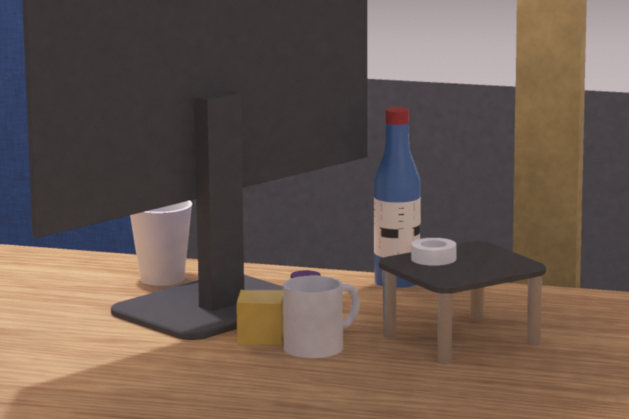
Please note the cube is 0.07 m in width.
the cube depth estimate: 3.65 m
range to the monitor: 3.72 m
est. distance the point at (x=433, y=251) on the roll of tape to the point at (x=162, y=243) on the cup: 0.53 m
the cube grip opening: 0.07 m
